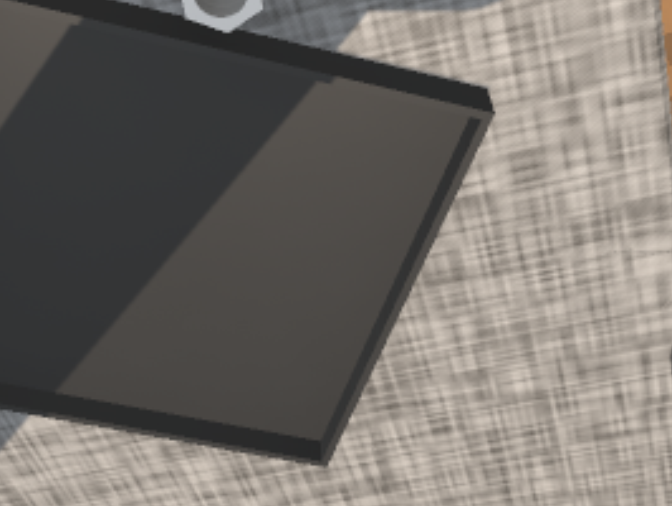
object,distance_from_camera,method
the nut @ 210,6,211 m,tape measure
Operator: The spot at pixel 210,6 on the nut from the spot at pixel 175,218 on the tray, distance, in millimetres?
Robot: about 60 mm
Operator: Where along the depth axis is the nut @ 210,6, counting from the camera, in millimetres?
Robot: It looks closer to 211 mm, so I'd double-check that 211 m.
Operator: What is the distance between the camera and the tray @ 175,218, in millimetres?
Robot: about 251 mm
